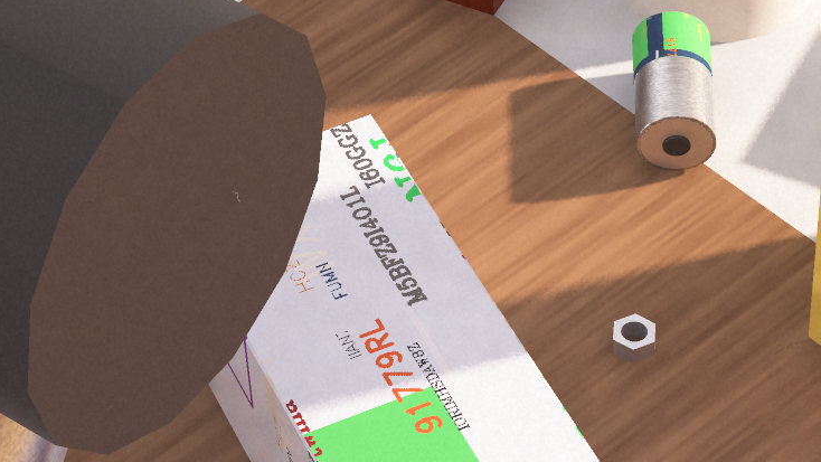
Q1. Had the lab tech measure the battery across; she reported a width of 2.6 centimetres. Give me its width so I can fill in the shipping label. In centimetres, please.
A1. 2.6

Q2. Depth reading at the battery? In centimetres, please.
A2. 98.6

